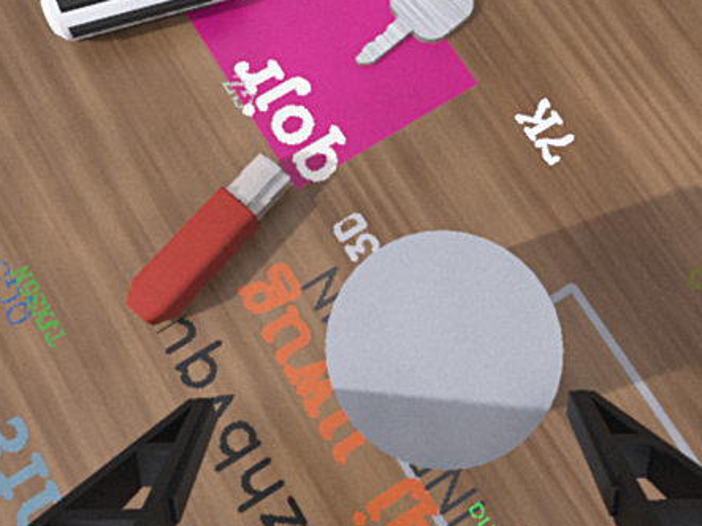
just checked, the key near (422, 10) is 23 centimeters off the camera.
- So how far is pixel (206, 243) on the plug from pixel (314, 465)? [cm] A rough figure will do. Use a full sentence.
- The segment joining pixel (206, 243) on the plug and pixel (314, 465) has a length of 7 centimeters.
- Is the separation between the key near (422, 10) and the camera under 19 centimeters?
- Nope
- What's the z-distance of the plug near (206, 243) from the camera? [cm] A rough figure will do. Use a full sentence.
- The distance between the lens and the plug near (206, 243) is 20 centimeters.
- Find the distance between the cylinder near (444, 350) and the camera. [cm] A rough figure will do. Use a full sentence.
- The cylinder near (444, 350) sits 15 centimeters from the camera.
